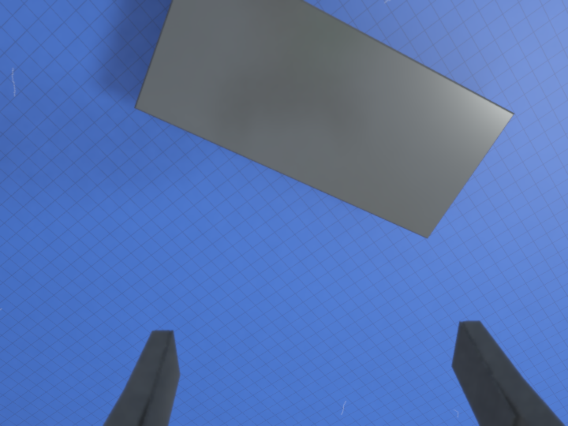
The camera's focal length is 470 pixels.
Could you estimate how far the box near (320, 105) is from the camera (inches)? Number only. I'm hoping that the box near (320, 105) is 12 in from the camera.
8.9
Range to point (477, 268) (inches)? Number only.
12.5
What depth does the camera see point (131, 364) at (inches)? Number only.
13.7
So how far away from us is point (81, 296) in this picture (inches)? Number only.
12.6
